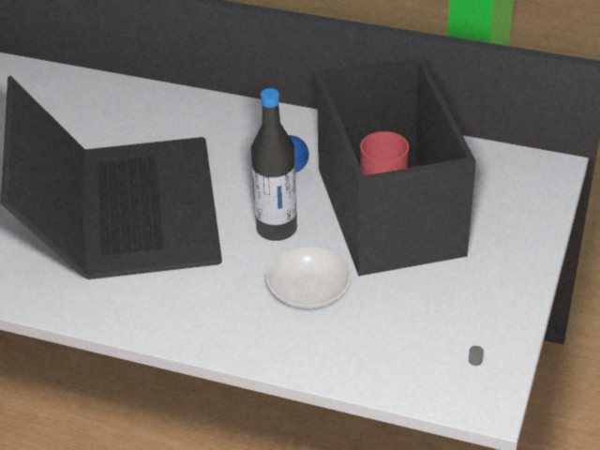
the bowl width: 0.14 meters
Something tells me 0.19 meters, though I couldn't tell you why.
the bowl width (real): 0.14 meters
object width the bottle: 0.07 meters
